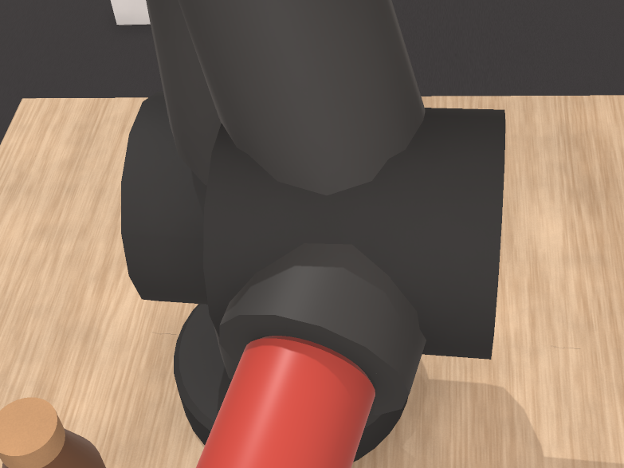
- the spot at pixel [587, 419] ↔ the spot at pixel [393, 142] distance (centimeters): 26
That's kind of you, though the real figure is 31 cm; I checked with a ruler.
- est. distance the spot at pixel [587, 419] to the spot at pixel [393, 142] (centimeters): 31
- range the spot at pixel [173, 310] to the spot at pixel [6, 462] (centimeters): 28
